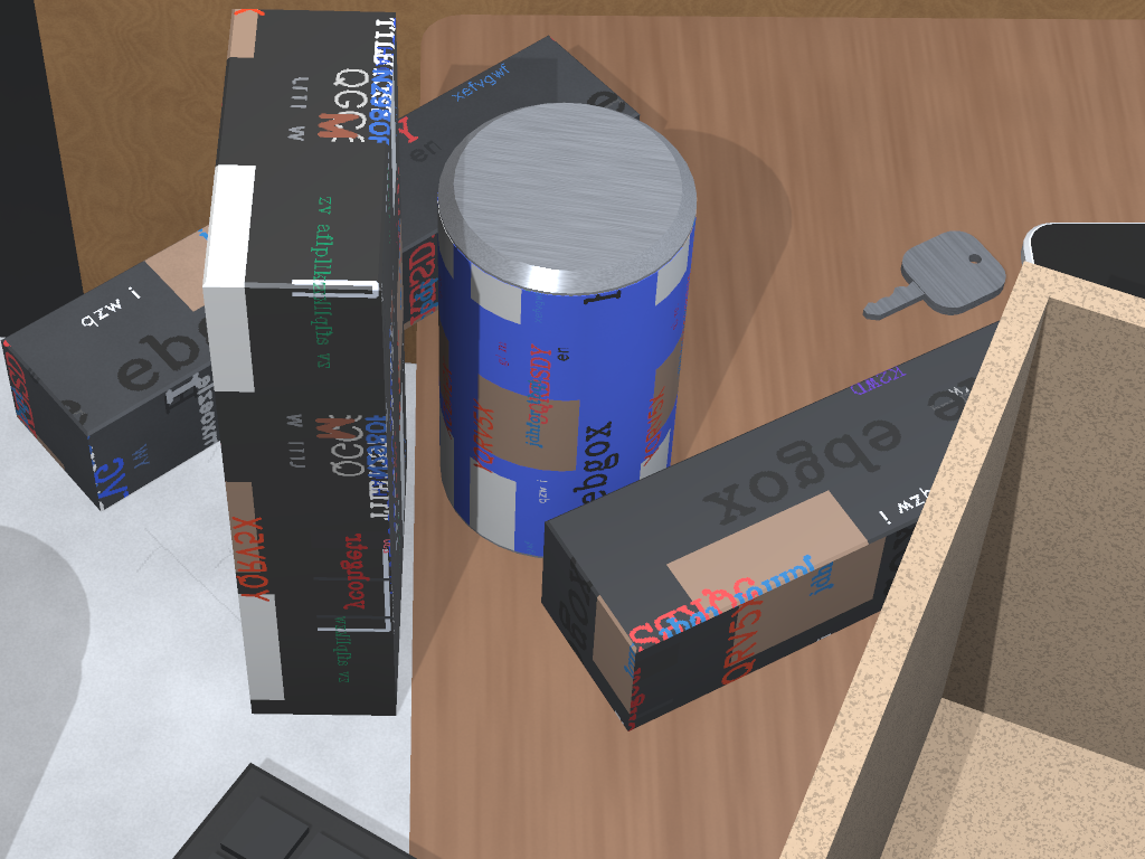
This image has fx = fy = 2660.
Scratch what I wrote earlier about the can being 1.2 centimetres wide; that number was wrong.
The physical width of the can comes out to 6.4 centimetres.
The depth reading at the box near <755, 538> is 71 centimetres.
